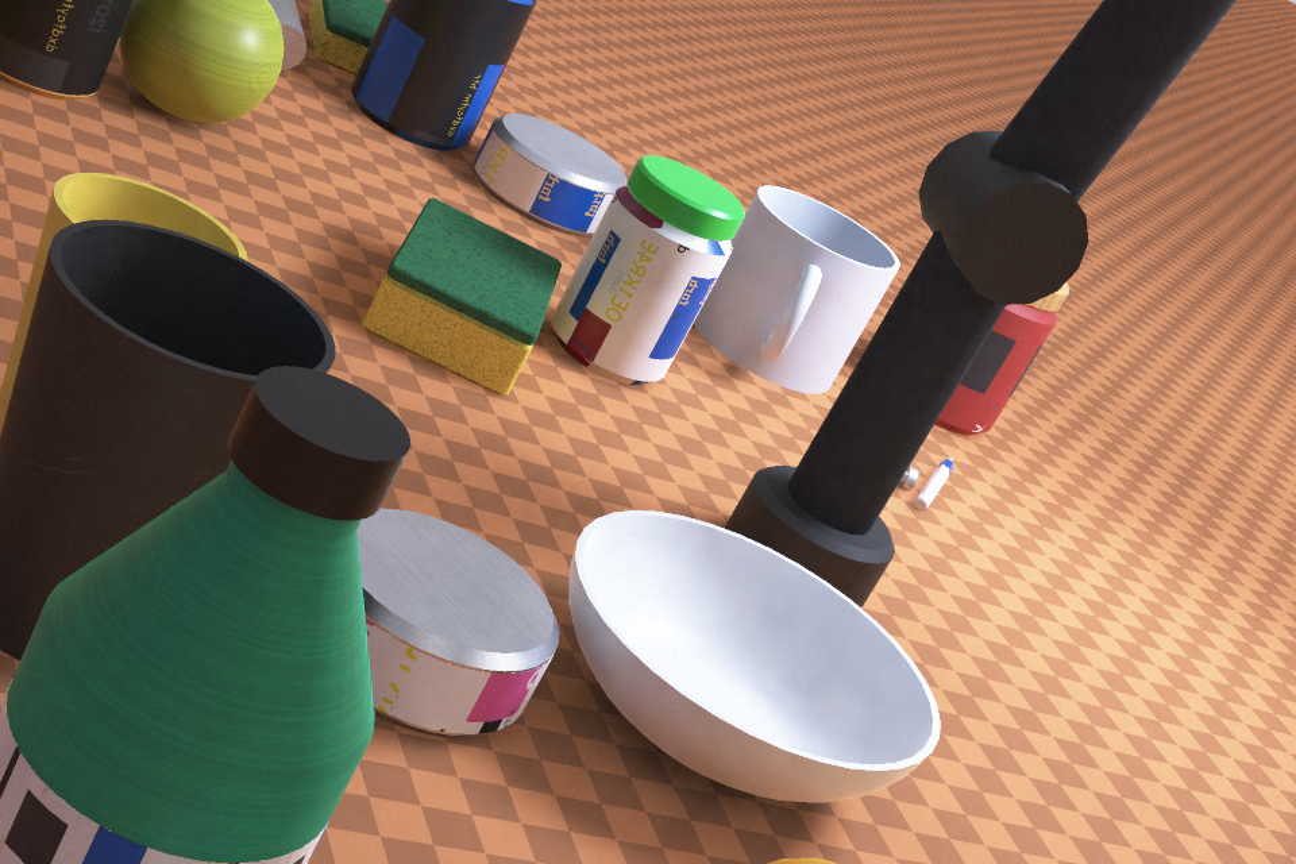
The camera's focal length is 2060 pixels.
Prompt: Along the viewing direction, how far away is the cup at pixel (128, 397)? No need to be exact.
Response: 55 cm.

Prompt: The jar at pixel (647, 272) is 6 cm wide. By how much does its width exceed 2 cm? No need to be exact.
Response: 4 cm.

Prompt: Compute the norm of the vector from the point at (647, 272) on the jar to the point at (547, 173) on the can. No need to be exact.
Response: 18 cm.

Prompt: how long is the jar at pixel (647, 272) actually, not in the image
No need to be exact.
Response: 11 cm.

